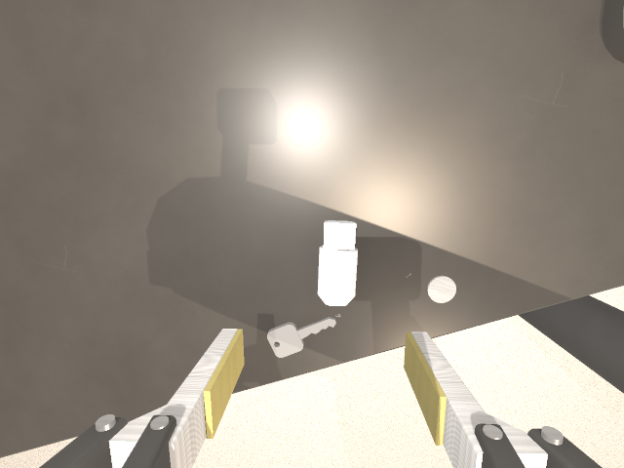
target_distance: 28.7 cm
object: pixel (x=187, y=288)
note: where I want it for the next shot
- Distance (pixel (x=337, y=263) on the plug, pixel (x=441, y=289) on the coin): 7.1 cm
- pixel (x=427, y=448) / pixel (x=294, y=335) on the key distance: 140.9 cm
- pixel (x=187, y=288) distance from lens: 21.6 cm
